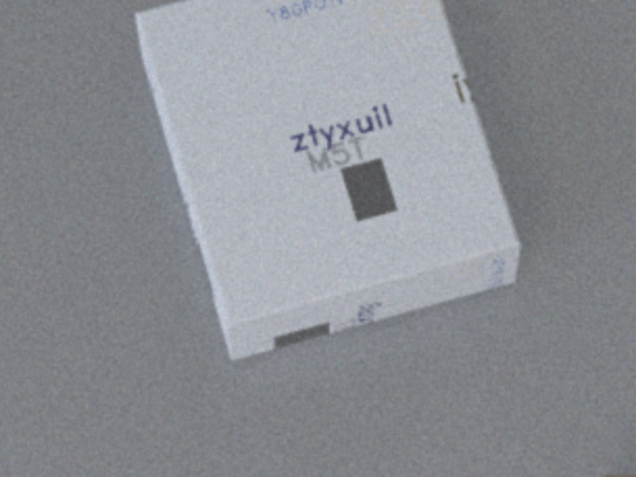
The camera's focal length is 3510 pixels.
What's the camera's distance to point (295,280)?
80.7 centimetres

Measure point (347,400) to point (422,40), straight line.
8.7 centimetres

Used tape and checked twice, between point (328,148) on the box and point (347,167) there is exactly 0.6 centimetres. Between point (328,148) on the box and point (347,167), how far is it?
0.6 centimetres

